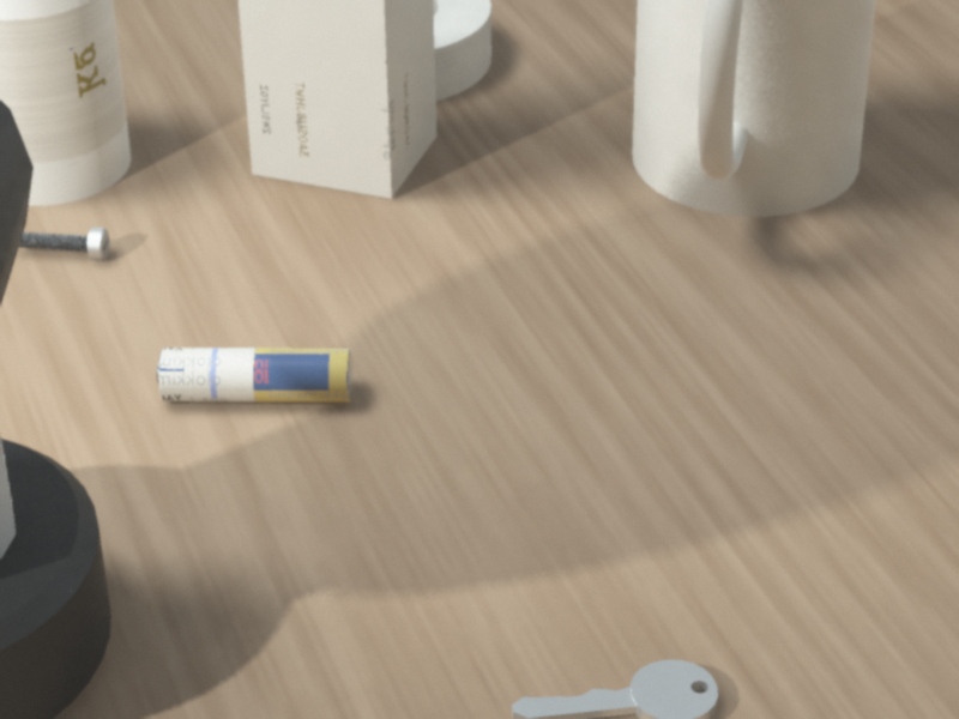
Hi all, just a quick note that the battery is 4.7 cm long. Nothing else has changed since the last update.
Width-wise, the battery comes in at 1.2 cm.
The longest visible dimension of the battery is 4.7 cm.
